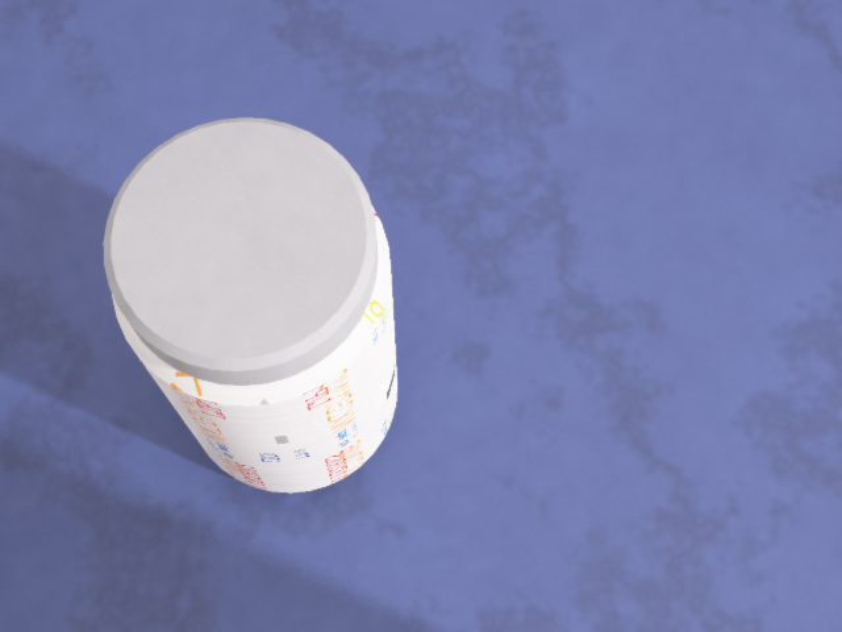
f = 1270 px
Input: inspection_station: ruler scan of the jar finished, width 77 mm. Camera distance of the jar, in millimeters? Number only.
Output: 337
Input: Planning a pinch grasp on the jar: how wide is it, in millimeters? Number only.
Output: 77
